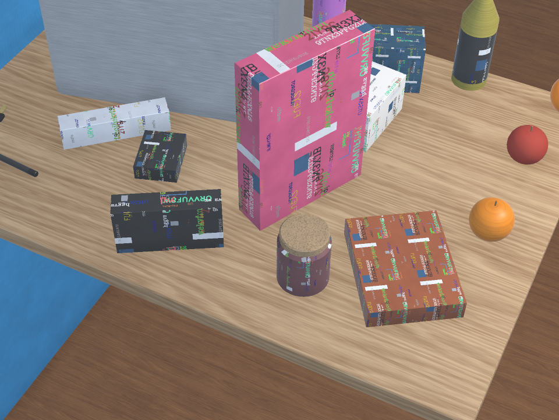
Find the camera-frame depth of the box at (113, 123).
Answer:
around 1.61 m
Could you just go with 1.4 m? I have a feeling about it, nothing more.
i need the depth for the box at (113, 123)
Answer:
around 1.61 m
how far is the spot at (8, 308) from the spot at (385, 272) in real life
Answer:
around 1.05 m
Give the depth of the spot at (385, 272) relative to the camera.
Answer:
around 1.41 m
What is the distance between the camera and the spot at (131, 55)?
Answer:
around 1.62 m
